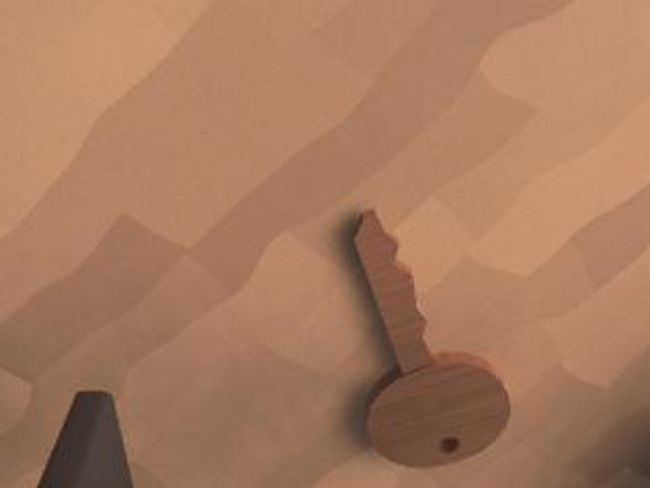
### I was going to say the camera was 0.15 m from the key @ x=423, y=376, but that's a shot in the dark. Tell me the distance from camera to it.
It's roughly 0.146 m from the lens.

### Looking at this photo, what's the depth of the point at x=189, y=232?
It's about 0.128 m away.

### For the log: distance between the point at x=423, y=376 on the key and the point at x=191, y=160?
About 0.054 m.

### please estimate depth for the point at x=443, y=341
About 0.146 m.

